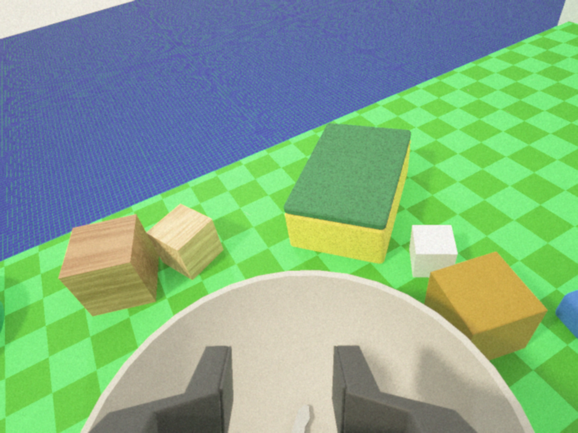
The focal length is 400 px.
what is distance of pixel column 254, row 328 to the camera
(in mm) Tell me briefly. Along the camera's viewing axis, pixel column 254, row 328 is 209 mm out.
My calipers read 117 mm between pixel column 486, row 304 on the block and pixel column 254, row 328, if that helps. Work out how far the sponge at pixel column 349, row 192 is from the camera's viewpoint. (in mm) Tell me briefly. The range from the camera to the sponge at pixel column 349, row 192 is 268 mm.
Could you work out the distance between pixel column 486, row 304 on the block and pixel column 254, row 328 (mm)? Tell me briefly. Pixel column 486, row 304 on the block and pixel column 254, row 328 are 117 mm apart.
